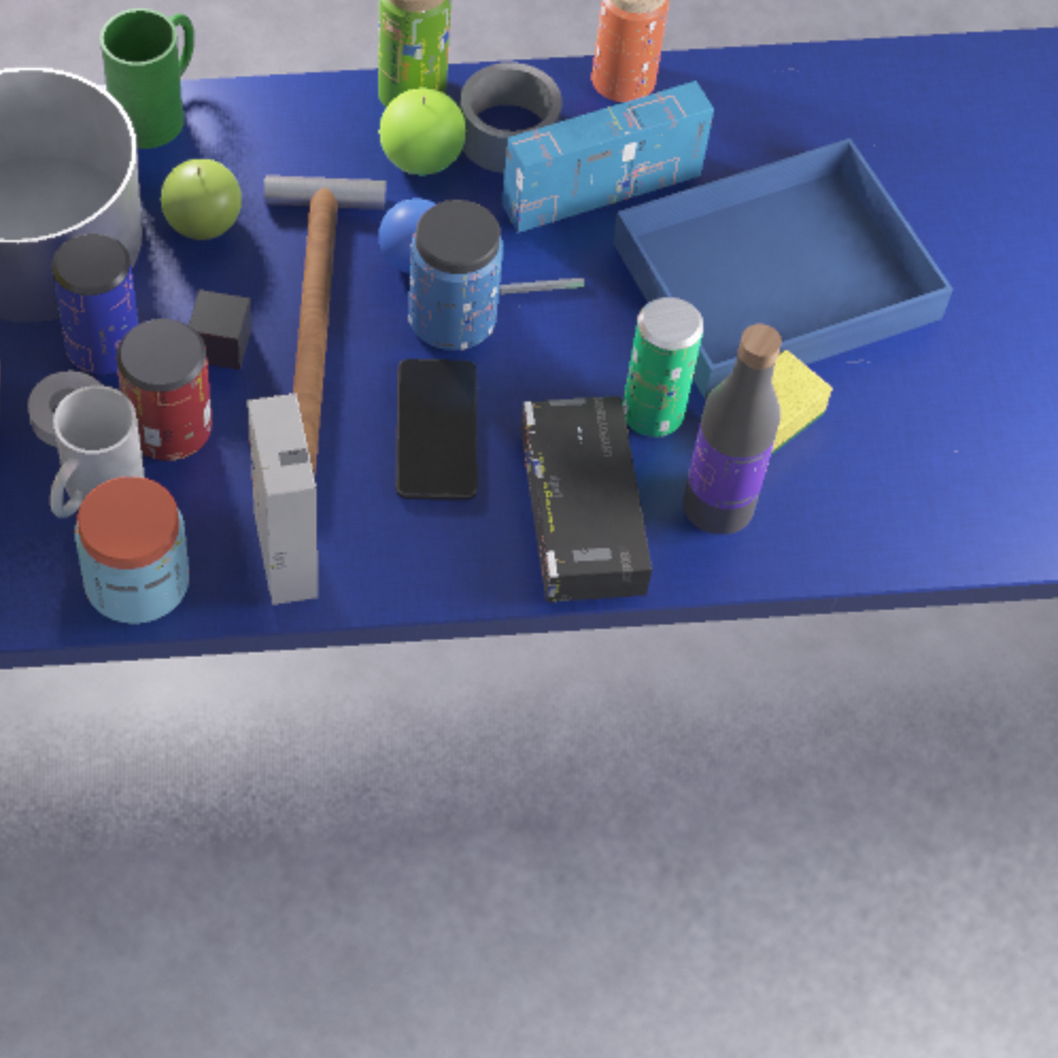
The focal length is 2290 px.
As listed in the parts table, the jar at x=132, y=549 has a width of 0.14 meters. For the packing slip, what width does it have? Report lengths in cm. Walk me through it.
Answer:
Actual size ~ 14.0 cm (from the question)
Answer: 14.0 cm
